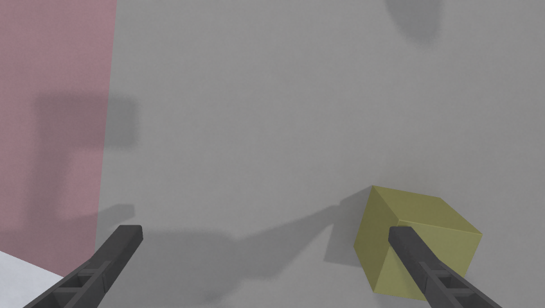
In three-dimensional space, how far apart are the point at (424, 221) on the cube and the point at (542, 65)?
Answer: 9.1cm
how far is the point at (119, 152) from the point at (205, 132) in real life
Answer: 4.3cm
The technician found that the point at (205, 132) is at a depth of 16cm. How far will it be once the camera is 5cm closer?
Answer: 11cm
